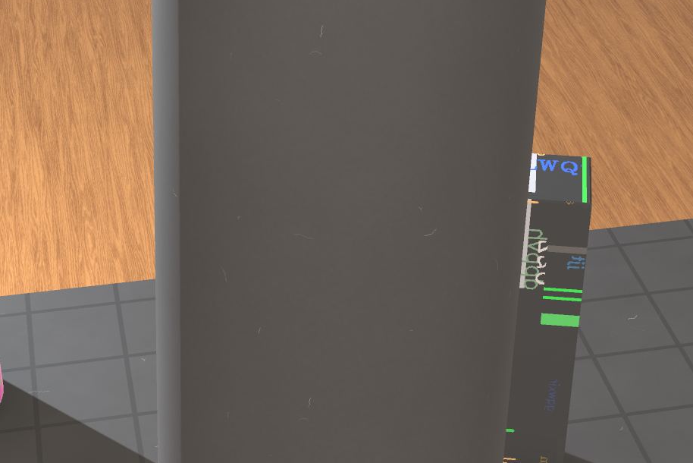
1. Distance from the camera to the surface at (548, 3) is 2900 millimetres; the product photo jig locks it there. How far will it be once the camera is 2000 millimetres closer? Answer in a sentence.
Going by the figure you gave, it's 900 millimetres.
